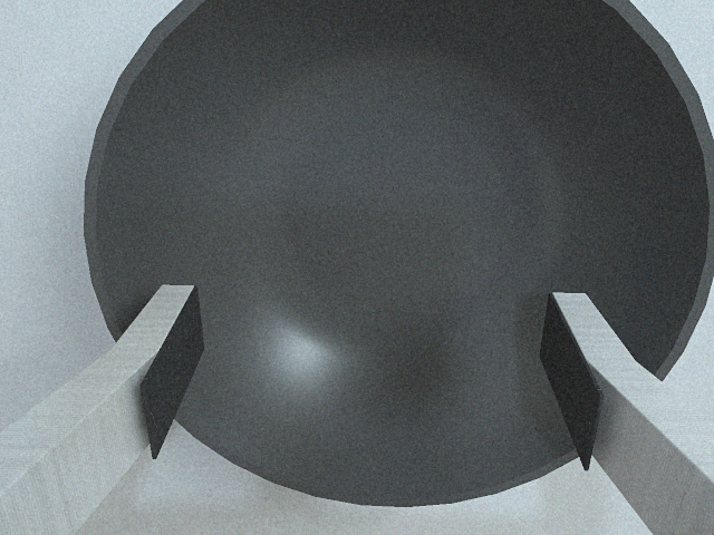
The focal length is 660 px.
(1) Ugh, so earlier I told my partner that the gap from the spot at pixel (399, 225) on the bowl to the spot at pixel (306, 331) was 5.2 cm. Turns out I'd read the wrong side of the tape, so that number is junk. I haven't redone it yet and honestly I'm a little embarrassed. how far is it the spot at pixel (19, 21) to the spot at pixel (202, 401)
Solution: Approx. 11.8 cm
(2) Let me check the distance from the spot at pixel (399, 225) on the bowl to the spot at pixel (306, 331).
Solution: Approx. 4.6 cm
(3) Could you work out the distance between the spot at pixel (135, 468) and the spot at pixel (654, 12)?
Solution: Approx. 22.9 cm
